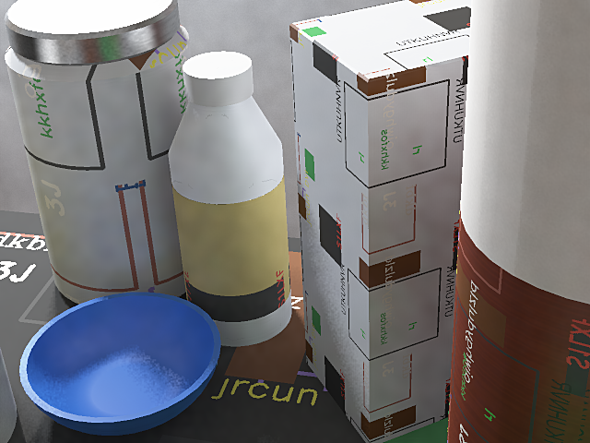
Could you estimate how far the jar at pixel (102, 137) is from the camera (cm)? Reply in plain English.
The jar at pixel (102, 137) is at a depth of 43 centimeters.
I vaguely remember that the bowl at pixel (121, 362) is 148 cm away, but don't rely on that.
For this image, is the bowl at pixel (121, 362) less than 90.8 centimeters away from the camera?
yes
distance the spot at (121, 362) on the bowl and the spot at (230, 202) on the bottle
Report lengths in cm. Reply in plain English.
The distance from the spot at (121, 362) on the bowl to the spot at (230, 202) on the bottle is 9.8 centimeters.
